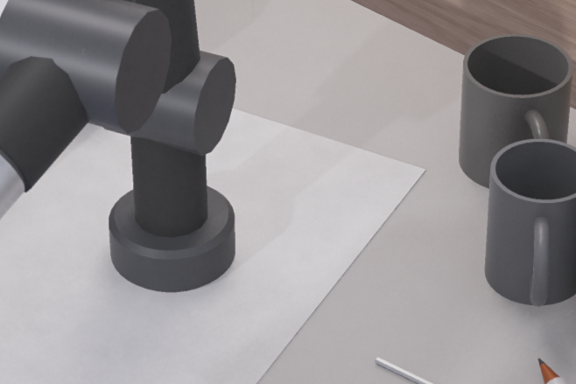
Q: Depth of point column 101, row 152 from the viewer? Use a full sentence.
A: The camera is separated from point column 101, row 152 by 5.5 feet.
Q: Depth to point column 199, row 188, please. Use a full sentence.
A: Point column 199, row 188 is at a depth of 5 feet.
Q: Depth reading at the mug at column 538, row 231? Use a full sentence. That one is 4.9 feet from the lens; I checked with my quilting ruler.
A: The mug at column 538, row 231 is at a depth of 4.9 feet.
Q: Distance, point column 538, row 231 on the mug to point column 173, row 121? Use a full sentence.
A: The direct distance between point column 538, row 231 on the mug and point column 173, row 121 works out to 0.8 feet.
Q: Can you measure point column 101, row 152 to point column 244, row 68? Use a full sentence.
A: From point column 101, row 152 to point column 244, row 68 it is 0.5 feet.
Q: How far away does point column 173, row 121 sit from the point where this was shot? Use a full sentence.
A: The camera sees point column 173, row 121 at a depth of 4.8 feet.
